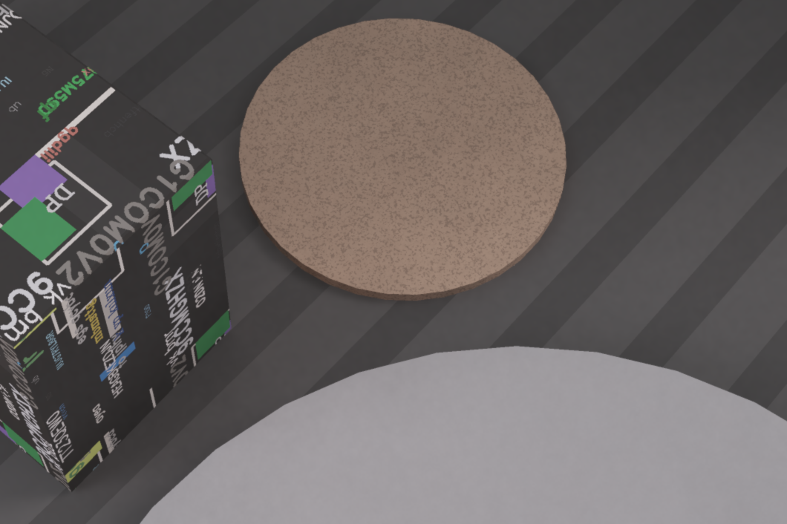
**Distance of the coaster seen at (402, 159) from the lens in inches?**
19.1 inches

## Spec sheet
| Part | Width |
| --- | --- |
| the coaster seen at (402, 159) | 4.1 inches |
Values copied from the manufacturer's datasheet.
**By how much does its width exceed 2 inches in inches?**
2.1 inches

